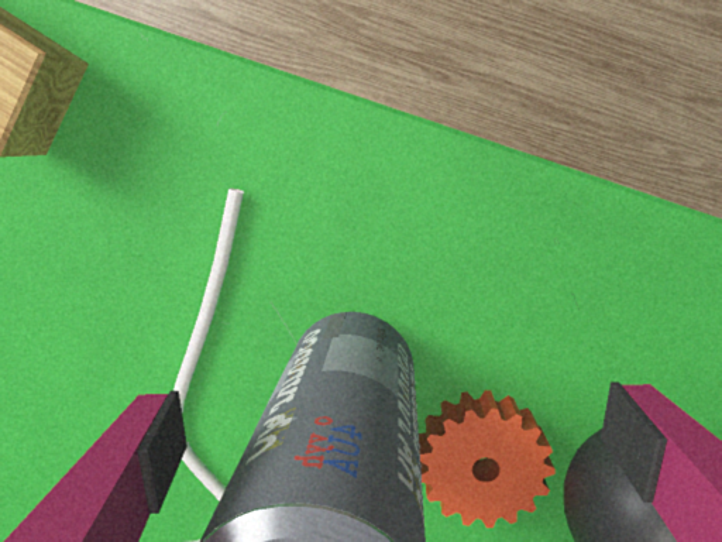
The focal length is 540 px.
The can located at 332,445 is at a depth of 13 cm.
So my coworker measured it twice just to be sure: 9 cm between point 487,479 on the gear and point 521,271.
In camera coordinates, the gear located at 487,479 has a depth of 23.3 cm.
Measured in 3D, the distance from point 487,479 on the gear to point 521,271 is 9 cm.
